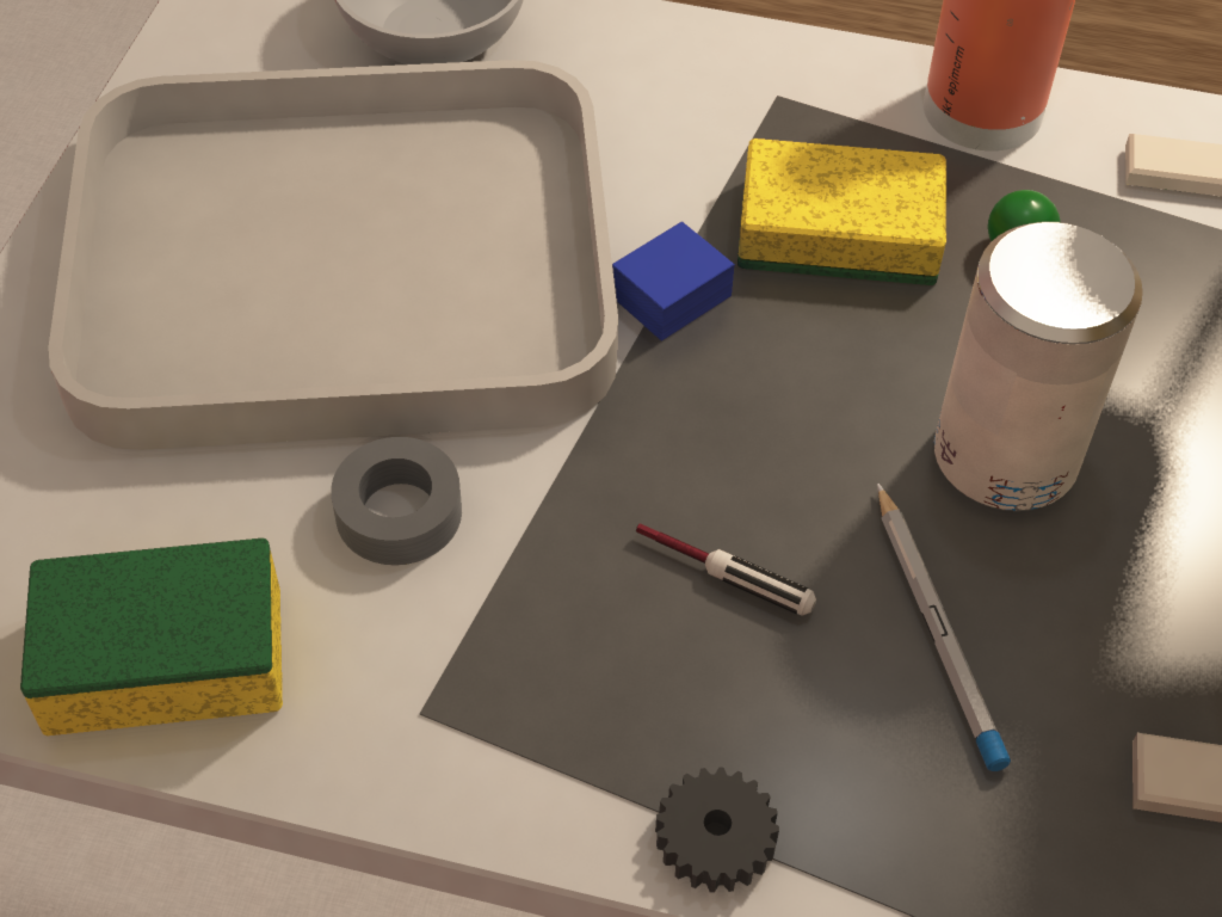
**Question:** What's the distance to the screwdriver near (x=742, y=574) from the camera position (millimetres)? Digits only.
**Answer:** 762

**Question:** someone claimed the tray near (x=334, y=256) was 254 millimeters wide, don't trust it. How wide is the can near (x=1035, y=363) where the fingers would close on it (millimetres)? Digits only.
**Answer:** 64

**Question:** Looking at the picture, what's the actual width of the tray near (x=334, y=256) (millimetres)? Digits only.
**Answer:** 258

